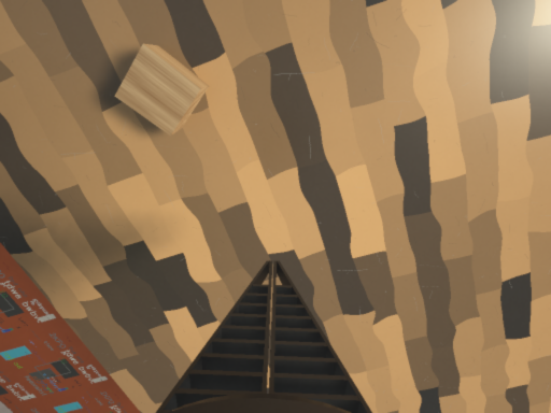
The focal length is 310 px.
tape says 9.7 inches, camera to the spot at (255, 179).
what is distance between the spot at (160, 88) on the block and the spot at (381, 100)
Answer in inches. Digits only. 5.8
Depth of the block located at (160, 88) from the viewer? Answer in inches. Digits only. 7.6
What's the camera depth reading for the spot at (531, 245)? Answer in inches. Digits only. 10.6
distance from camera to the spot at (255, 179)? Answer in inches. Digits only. 9.7
